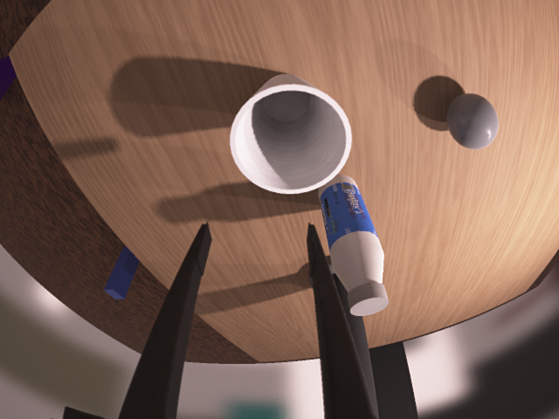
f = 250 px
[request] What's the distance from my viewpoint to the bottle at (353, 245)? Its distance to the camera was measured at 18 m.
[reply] That 18 m doesn't fit this picture. I'd estimate 18.4 centimeters.
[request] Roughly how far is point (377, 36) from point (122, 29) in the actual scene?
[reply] 22.8 centimeters
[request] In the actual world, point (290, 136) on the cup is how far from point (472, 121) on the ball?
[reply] 16.7 centimeters
